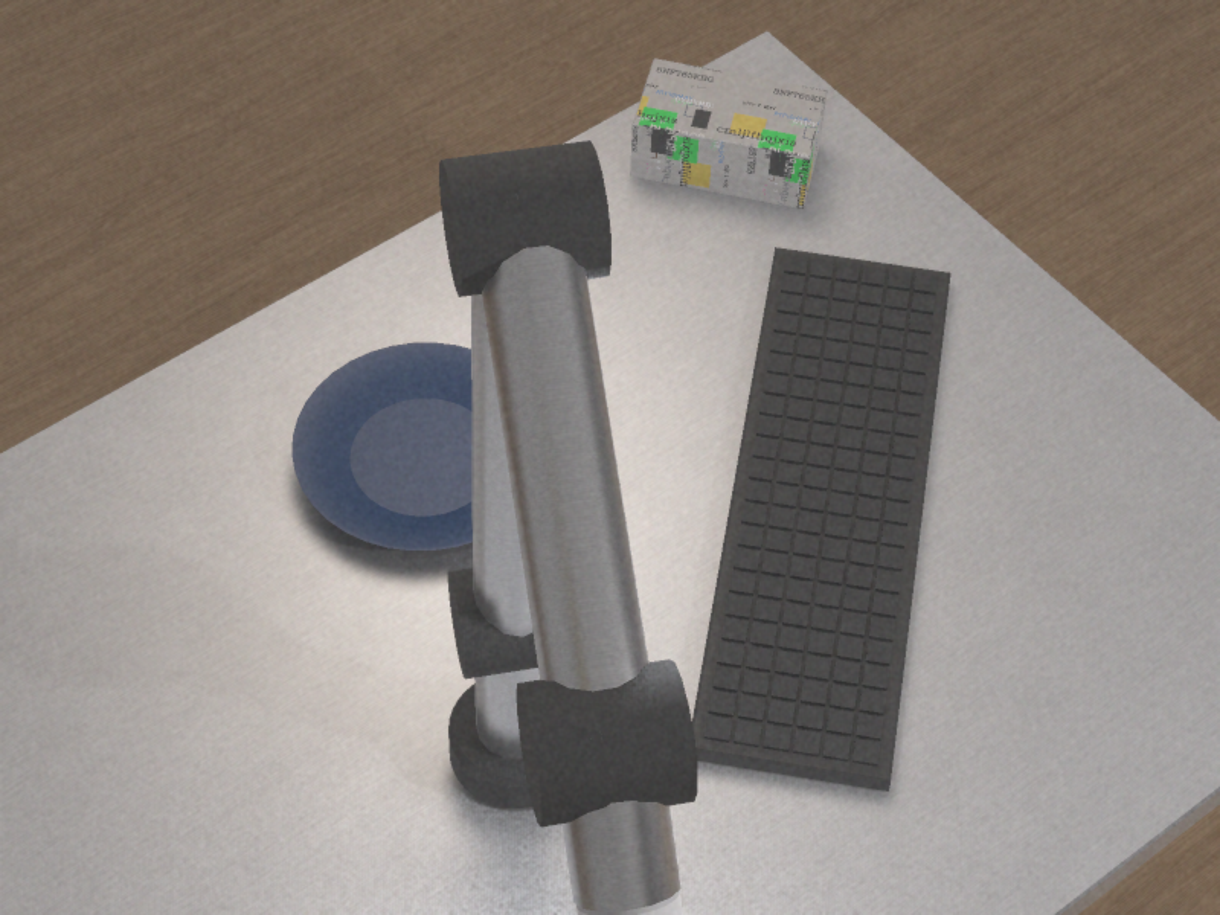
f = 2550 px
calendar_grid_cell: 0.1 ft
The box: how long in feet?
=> 0.5 ft.
